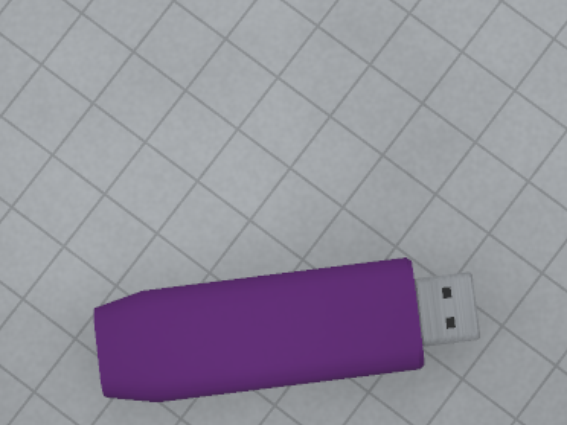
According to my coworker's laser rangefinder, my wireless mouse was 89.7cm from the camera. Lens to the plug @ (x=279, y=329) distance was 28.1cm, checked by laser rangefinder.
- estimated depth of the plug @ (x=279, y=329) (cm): 28.1
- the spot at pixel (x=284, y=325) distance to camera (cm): 28.1
